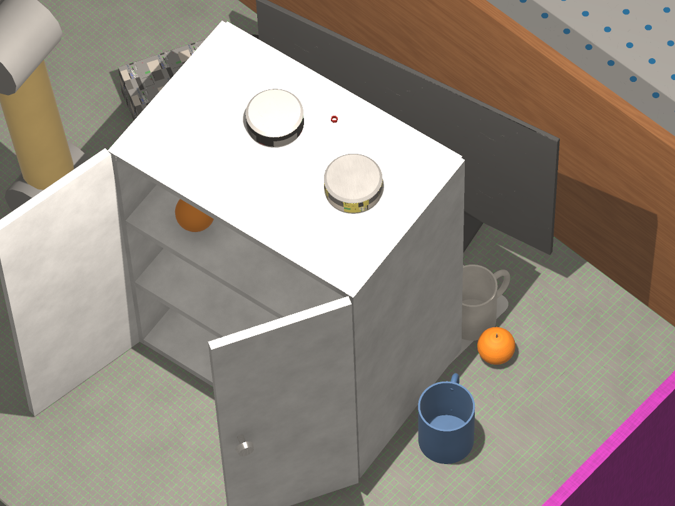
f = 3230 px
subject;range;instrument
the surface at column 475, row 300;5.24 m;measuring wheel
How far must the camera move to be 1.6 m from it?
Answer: 3.64 m
